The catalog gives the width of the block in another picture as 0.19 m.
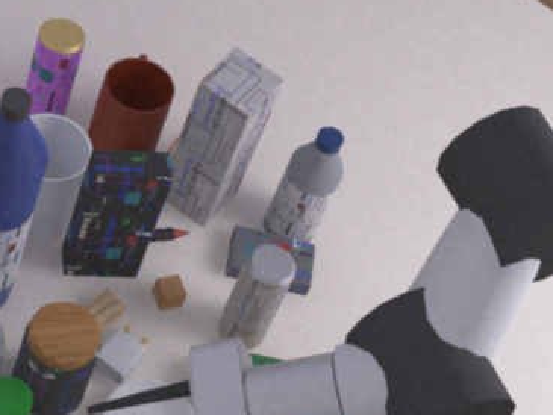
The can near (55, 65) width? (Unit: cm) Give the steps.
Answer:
Depth: about 199.3 cm
Opposite edges: (32, 62), (76, 74)
Apparent span = sqrt((76 - 32)^2 + (74 - 62)^2) = 46 px
Focal length: about 1780 px
Physical span = depth * apparent span / focal length = 199.3 * 46 / 1780 = 5.2 cm
